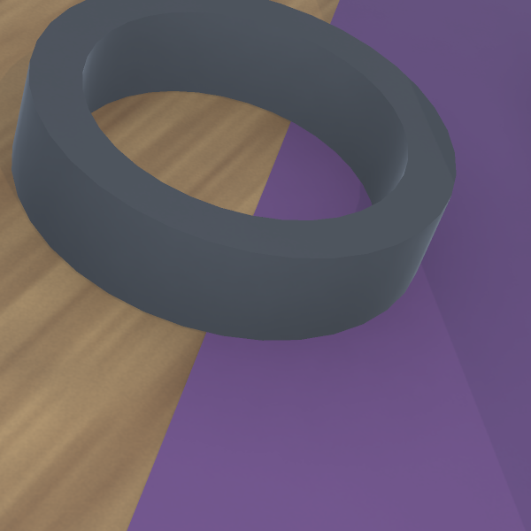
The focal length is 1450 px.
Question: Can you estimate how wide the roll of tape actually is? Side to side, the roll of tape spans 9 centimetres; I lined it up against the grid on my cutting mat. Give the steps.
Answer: Actual size = 9.0 cm (given)
There's nothing to calculate: the width is 9.0 cm.
